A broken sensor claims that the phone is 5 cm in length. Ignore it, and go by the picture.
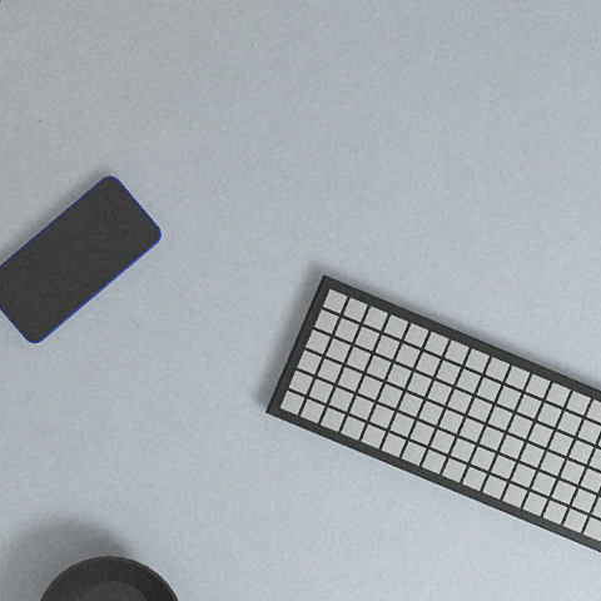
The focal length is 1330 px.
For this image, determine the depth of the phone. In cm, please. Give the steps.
Real span ≈ 15.0 cm
Opposite edges: (6, 315), (138, 203)
Span in the image = √((138 − 6)² + (315 − 203)²) = 173 px
Distance from the camera = focal length × real span / span in the image = 1330 × 15.0 / 173 = 115.3 cm
